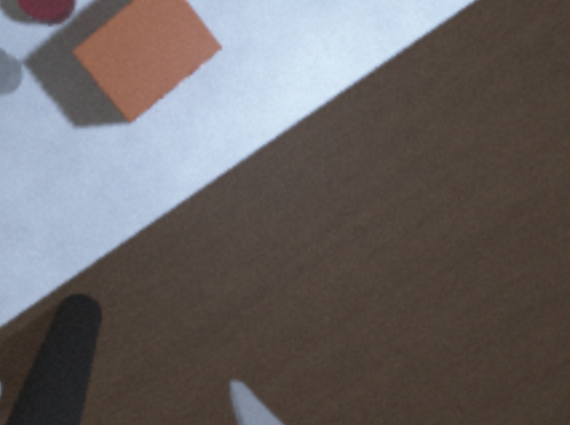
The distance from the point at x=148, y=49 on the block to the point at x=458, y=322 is 1027 mm.
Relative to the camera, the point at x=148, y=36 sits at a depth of 271 mm.
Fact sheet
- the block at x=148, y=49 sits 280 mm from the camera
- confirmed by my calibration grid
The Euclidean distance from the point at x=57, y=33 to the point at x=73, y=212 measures 121 mm.
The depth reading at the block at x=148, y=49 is 280 mm.
